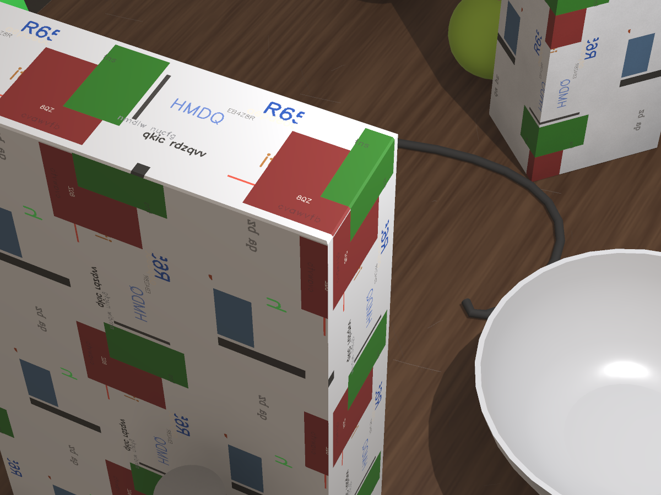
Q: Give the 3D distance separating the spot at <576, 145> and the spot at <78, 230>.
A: around 443 millimeters
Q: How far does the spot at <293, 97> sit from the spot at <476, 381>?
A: around 296 millimeters
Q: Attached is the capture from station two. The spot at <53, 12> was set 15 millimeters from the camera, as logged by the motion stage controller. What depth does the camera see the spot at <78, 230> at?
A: around 570 millimeters
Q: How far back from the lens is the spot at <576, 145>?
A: around 932 millimeters
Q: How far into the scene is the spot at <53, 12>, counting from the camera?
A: It looks closer to 1051 millimeters, so I'd double-check that 15 millimeters.
